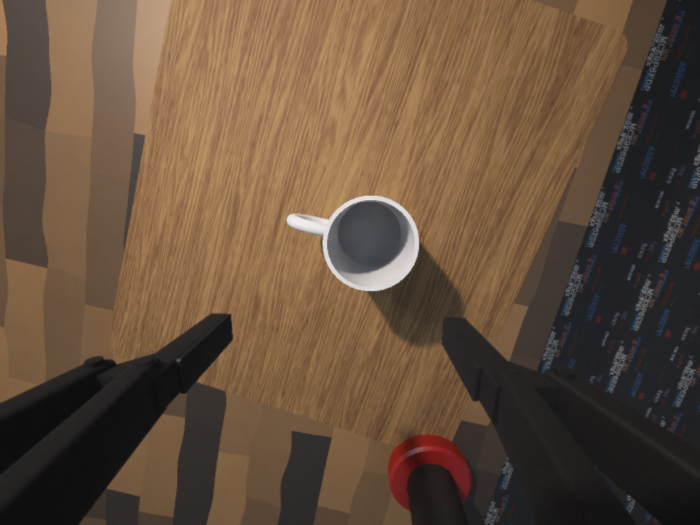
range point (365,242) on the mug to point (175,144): 0.211 metres
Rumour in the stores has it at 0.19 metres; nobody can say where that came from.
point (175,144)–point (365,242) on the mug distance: 0.211 metres
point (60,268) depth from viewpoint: 0.334 metres
